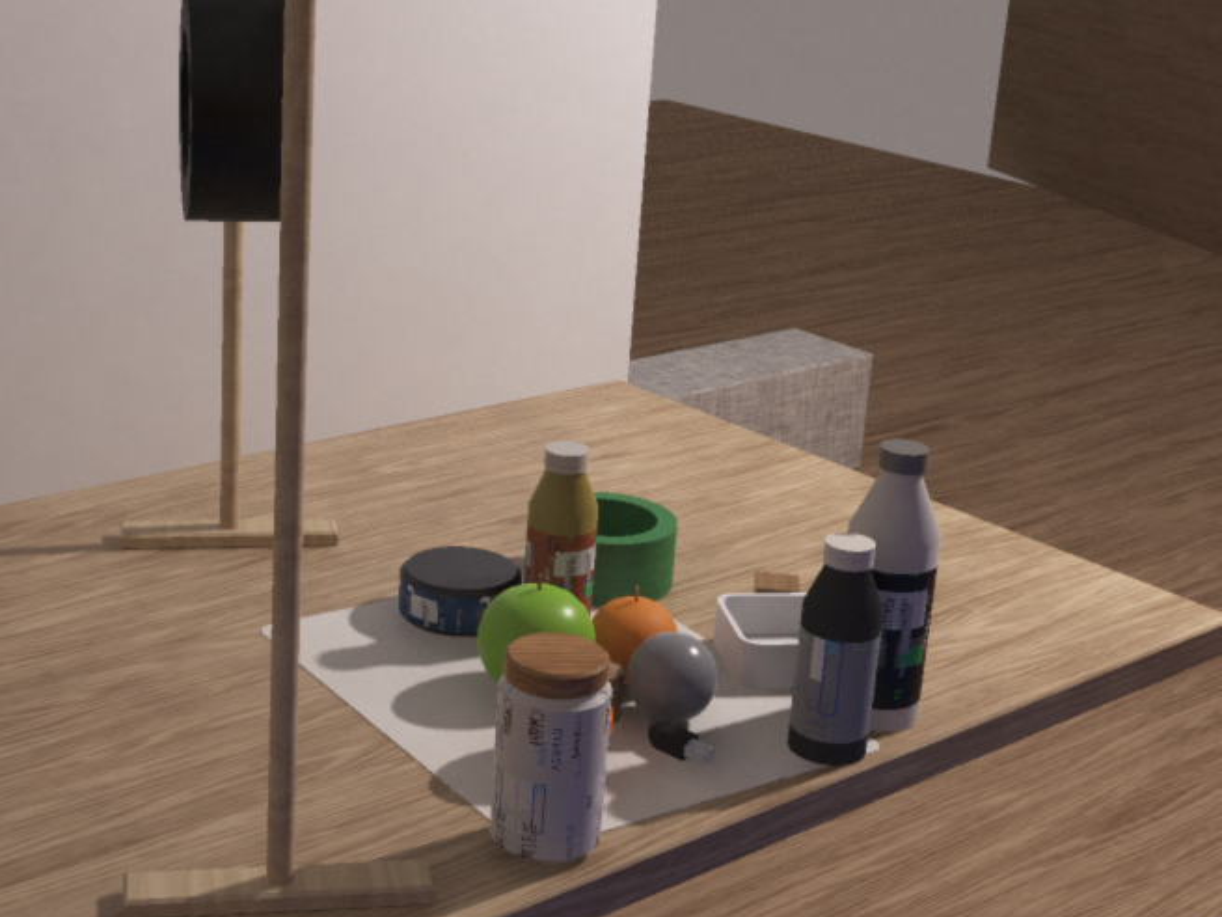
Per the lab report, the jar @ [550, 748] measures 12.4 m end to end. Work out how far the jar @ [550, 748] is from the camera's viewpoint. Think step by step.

12.4 m can't be right, so I'll go by the picture.
Physical span ≈ 12.4 cm
Opposite edges: (541, 863), (559, 633)
Apparent span = √((559 − 541)² + (863 − 633)²) = 231 px
Focal length ≈ 2050 px
Depth = focal length × physical span ÷ apparent span = 2050 × 12.4 ÷ 231 = 110.0 cm
